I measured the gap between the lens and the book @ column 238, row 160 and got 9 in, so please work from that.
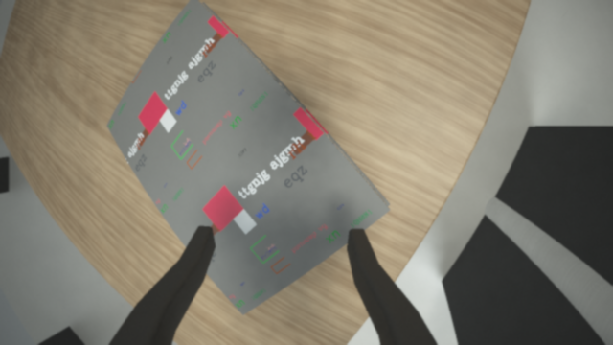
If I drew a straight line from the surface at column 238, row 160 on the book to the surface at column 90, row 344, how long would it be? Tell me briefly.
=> I get 111 in.
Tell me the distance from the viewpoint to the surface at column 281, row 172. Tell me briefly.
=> It's 9 in away.
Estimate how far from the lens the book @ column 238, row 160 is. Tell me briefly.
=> That's 9 in.
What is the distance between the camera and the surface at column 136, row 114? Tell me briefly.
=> Depth: 10 in.
